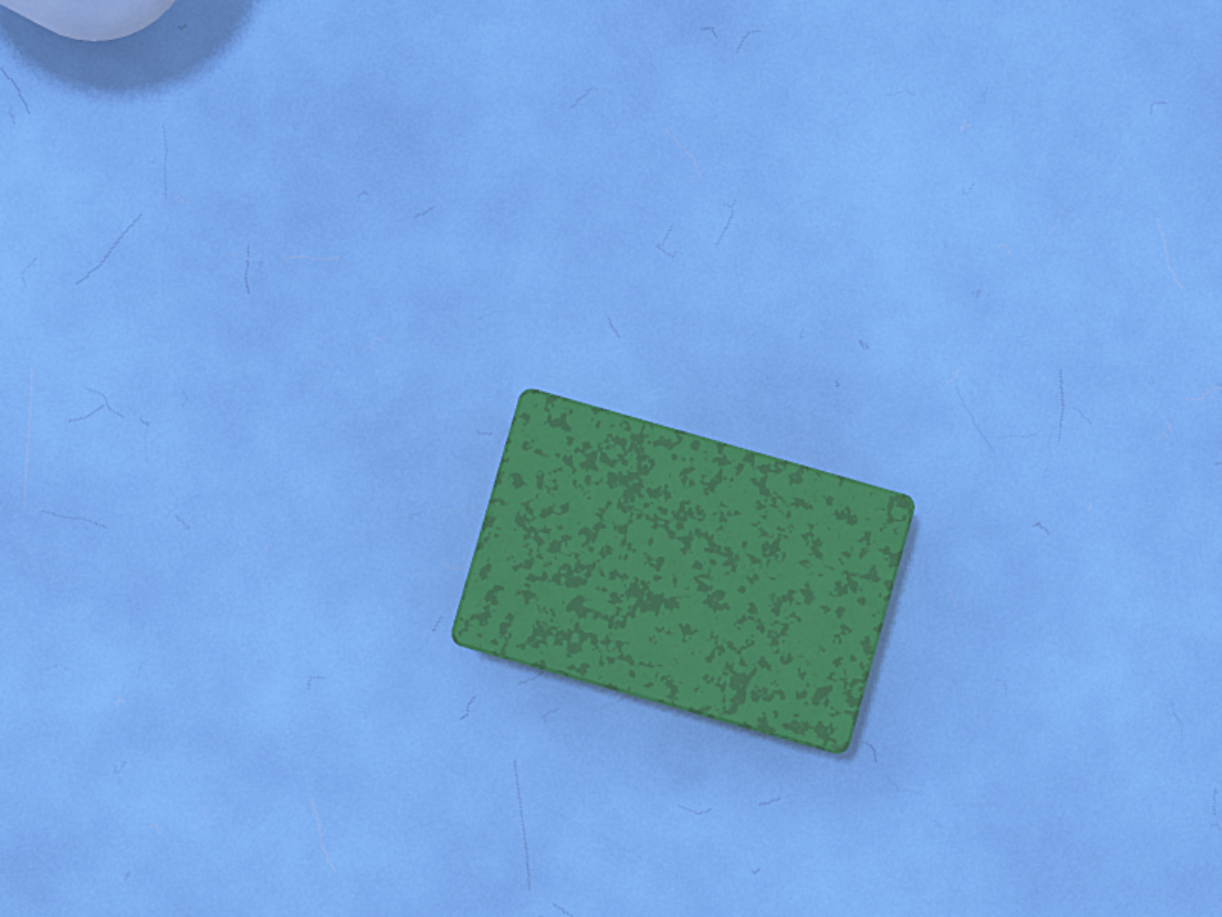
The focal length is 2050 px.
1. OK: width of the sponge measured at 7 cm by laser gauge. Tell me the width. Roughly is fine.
7 cm
